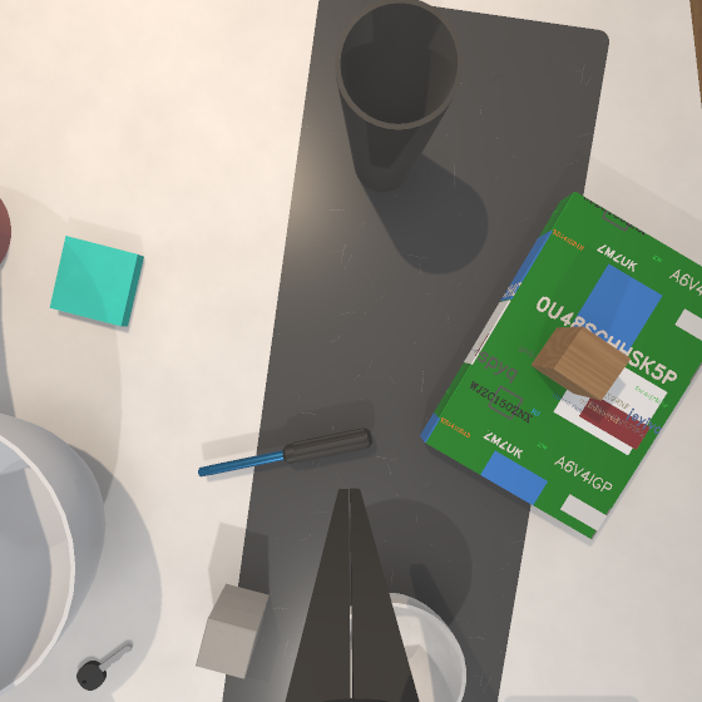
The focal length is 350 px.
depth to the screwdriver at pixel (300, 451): 27.9cm
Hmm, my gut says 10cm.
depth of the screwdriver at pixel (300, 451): 27.9cm
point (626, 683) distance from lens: 30.2cm
